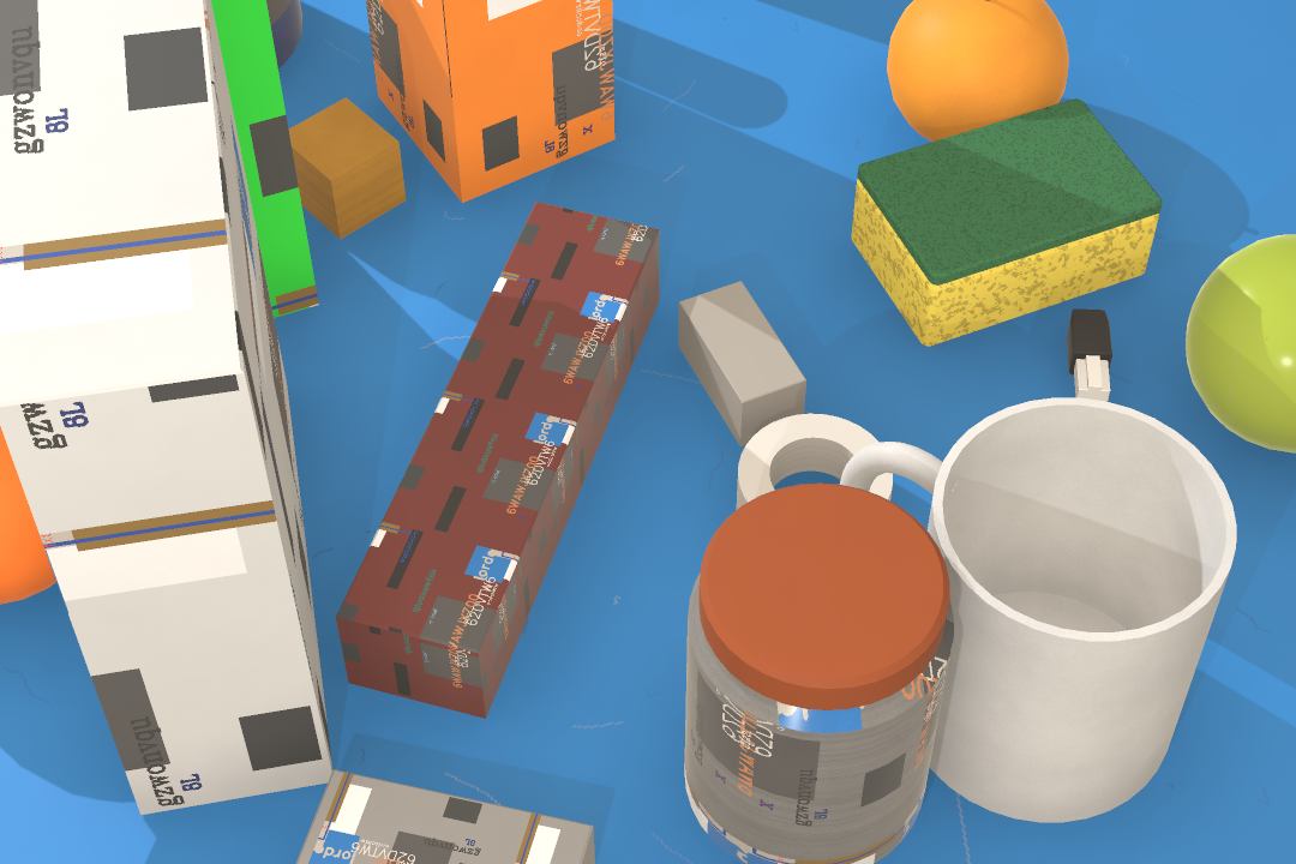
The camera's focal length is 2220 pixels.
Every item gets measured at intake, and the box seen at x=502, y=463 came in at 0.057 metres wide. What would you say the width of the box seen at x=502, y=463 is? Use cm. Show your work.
Physical span ≈ 5.7 cm, as given
Answer: 5.7 cm
